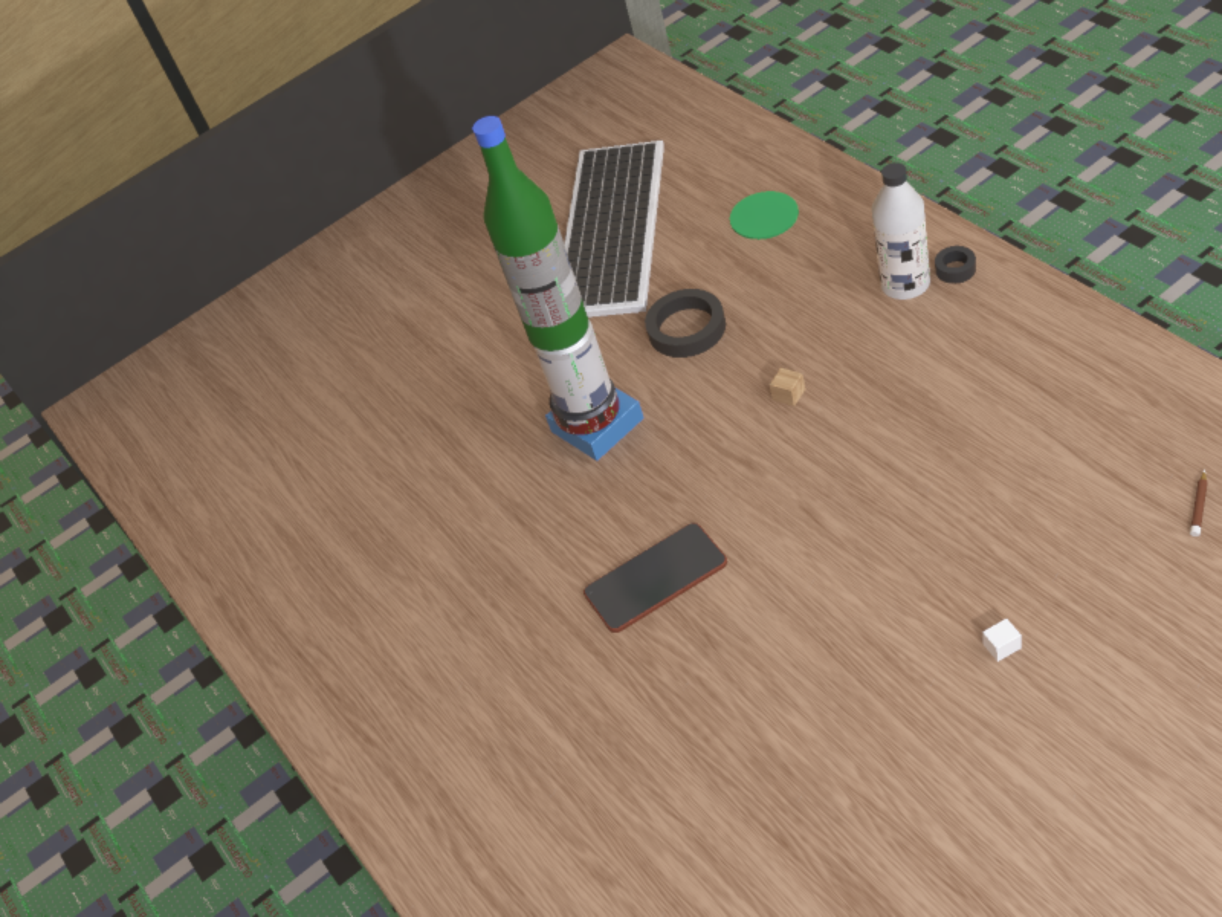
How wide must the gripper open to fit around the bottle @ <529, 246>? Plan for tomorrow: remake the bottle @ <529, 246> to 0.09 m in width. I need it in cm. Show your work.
Depth ≈ 161.3 cm
Endpoints: (492, 243), (557, 222)
Size in the image = √((557 − 492)² + (243 − 222)²) = 68 px
Focal length ≈ 1460 px
True size = depth × size in the image / focal length = 161.3 × 68 / 1460 = 7.5 cm
